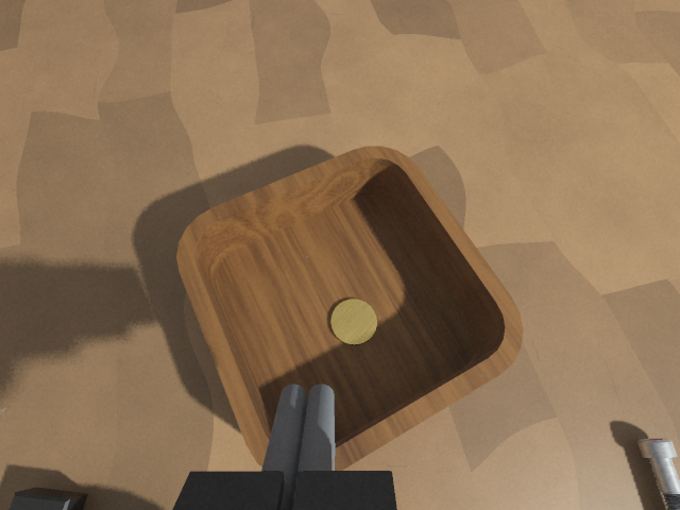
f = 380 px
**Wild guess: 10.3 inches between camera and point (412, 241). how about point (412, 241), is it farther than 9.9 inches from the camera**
Nope

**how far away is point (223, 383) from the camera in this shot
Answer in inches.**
5.7 inches

